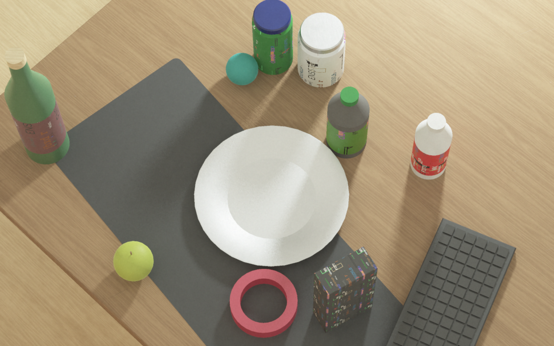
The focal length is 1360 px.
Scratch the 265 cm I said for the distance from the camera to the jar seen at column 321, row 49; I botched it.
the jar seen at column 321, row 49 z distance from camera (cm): 226
